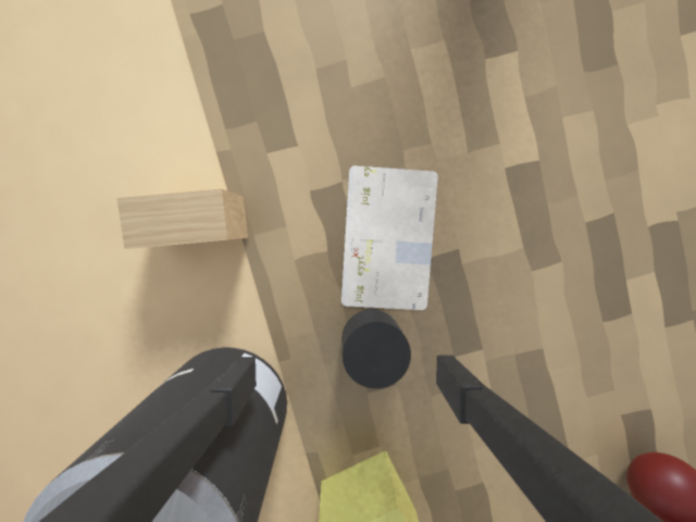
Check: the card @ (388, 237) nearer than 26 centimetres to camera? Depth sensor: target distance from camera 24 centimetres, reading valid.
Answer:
yes
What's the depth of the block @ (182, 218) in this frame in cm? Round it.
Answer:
That's 19 centimetres.
